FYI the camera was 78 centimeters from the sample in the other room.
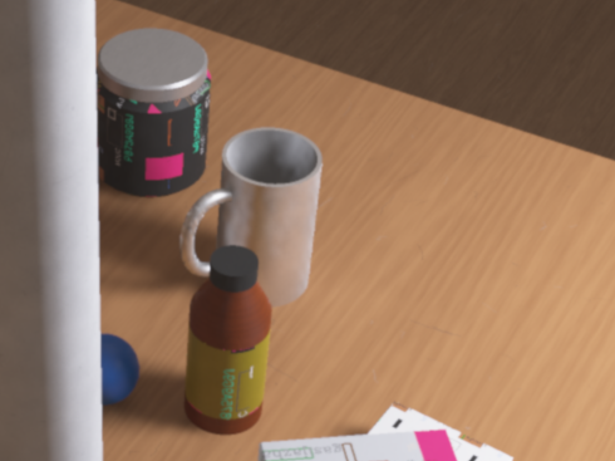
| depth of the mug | 111.7 centimeters |
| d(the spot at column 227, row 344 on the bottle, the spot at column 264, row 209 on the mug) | 13 centimeters |
